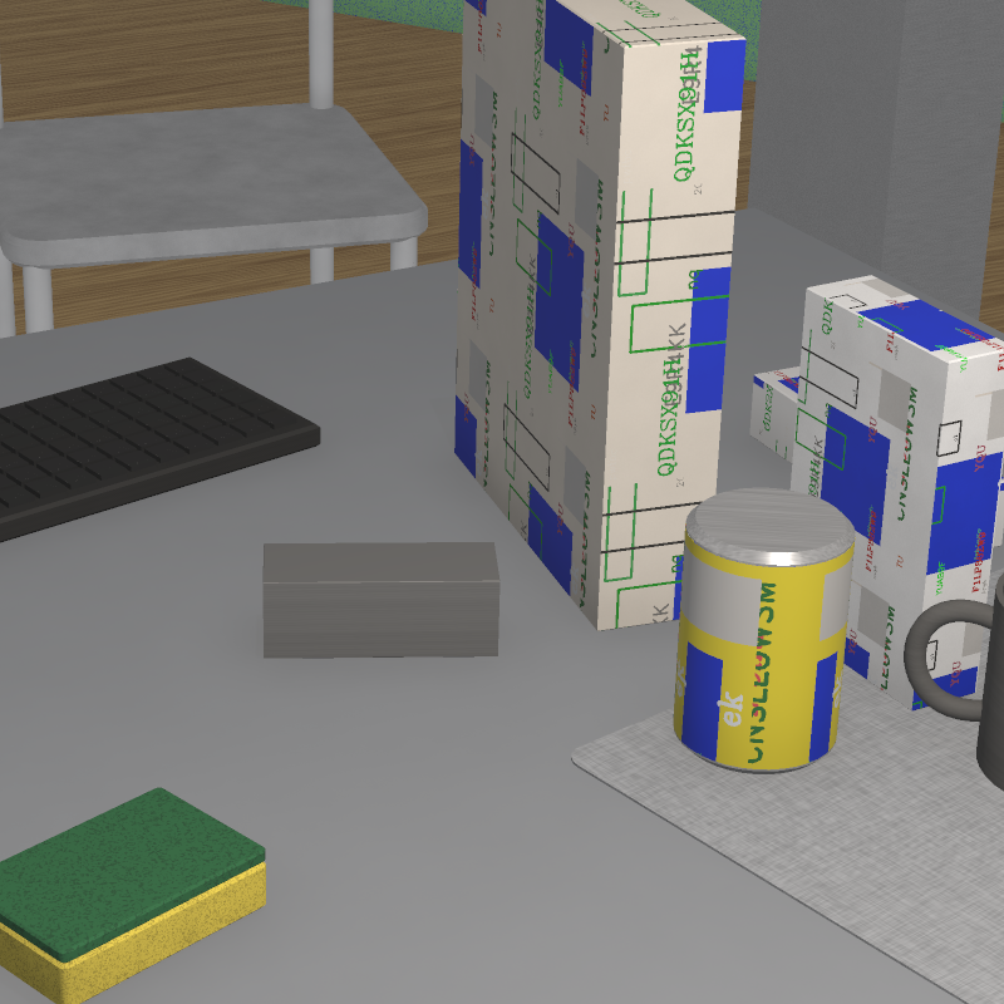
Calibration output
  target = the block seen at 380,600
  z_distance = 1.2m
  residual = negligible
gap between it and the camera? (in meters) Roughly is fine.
You said it's 1.2m.
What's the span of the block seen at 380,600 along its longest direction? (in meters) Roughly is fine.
0.1m.
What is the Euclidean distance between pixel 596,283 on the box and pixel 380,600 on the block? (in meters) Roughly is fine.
Straight line: 0.2m.
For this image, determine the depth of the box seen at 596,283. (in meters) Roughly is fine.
The camera is 1.2m from the box seen at 596,283.
